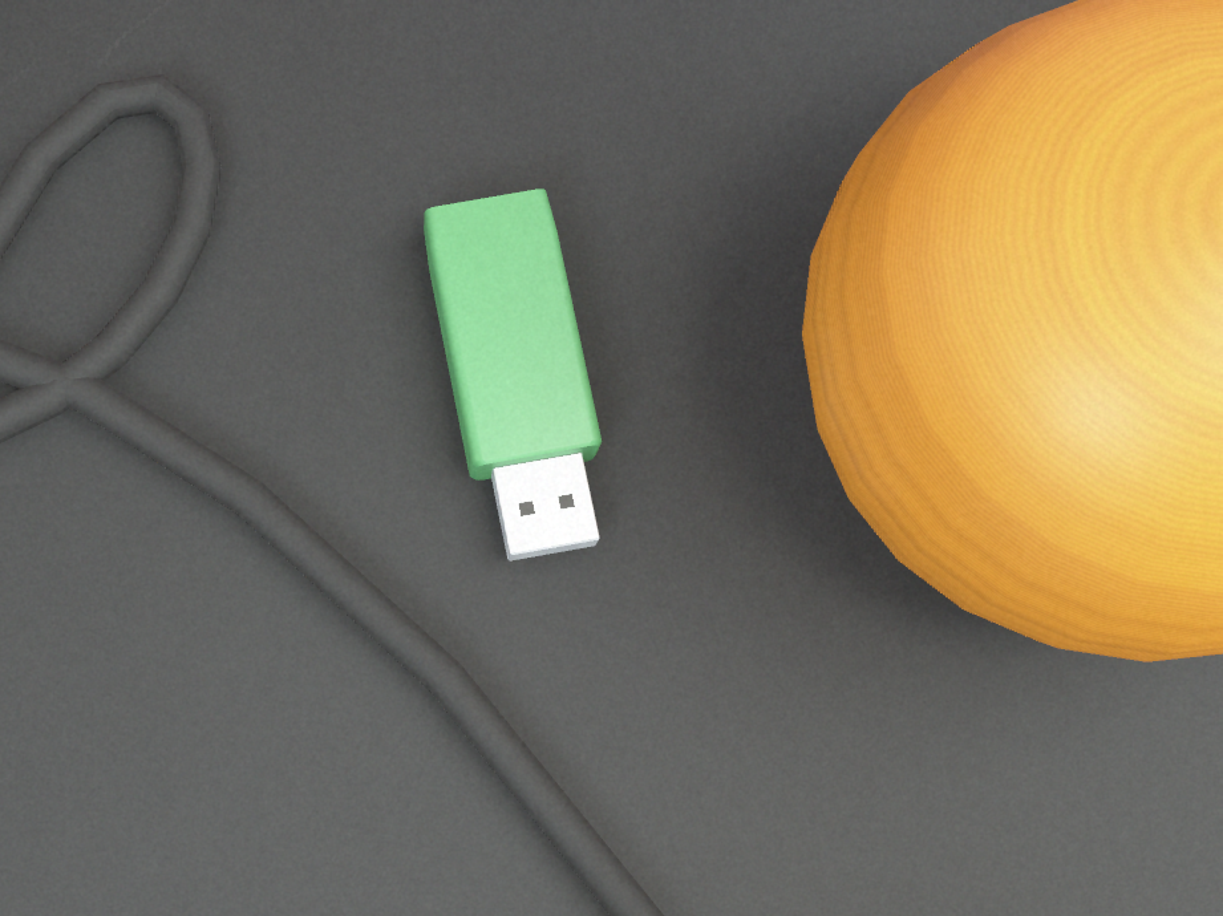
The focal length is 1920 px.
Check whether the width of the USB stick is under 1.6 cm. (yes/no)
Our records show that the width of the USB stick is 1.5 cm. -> yes
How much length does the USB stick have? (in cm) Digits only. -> 4.1
